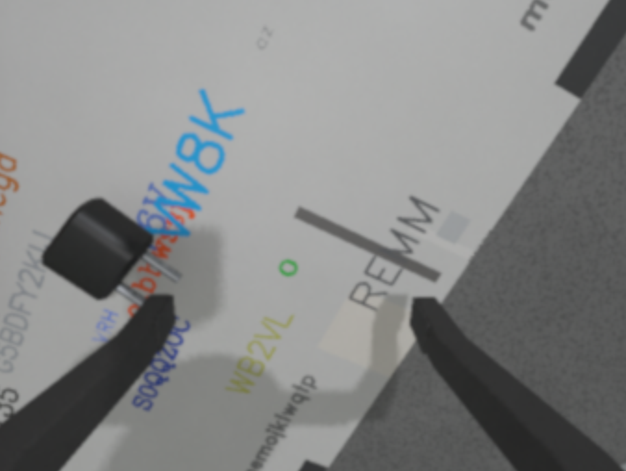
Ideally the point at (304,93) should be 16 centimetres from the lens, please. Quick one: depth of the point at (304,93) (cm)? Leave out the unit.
13.5
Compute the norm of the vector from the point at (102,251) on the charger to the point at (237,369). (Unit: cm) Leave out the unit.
8.8
